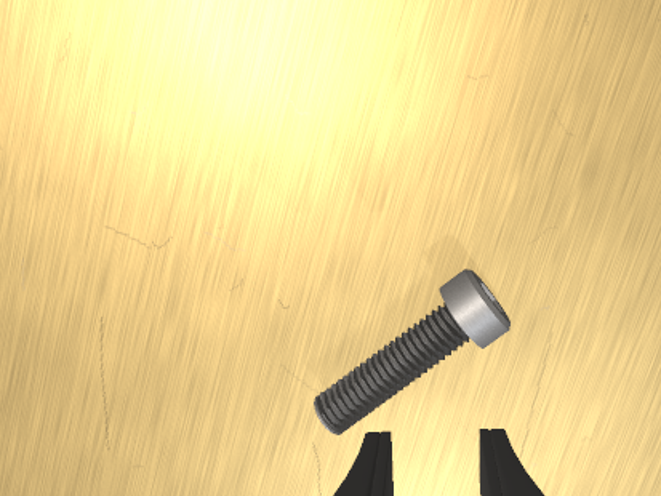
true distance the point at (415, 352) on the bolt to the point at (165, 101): 4.7 inches
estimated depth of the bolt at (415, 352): 7.2 inches
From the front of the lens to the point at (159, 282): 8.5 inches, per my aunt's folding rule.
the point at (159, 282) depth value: 8.5 inches
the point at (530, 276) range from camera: 7.5 inches
